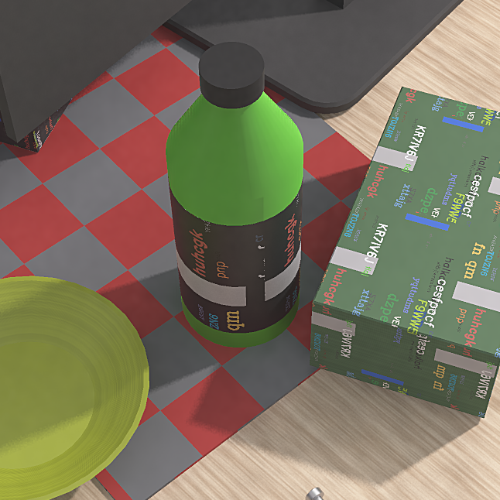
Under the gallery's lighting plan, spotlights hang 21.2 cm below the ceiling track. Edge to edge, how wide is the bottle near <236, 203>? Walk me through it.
Depth ≈ 62.4 cm
Opposite edges: (170, 194), (302, 194)
Size in pixels = 302 - 170 = 132 px
Focal length ≈ 1260 px
Physical size = depth · size in pixels / focal length = 62.4 · 132 / 1260 = 6.5 cm
